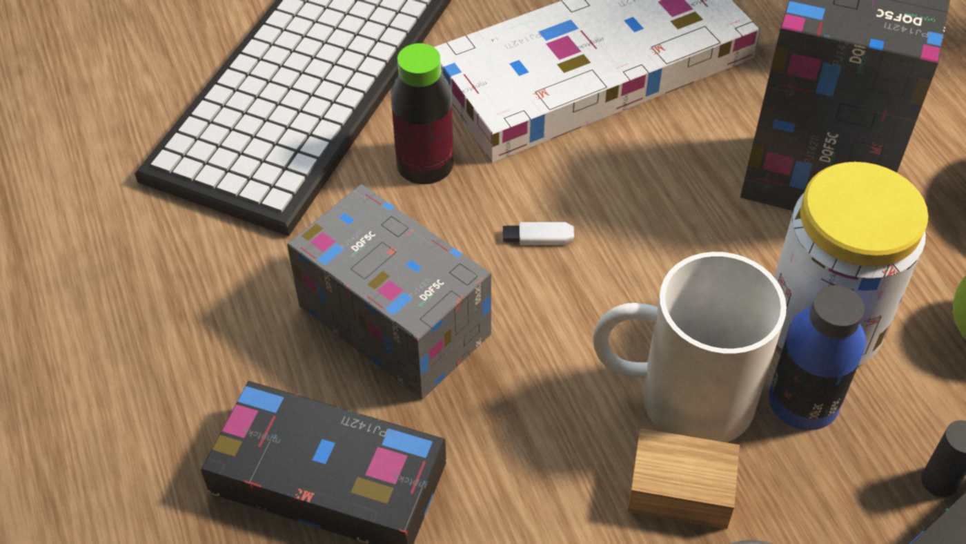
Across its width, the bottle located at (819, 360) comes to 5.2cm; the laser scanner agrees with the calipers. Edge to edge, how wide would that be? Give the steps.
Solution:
Real span = 5.2 cm (your figure)
No estimate is needed, so the answer is 5.2 cm.
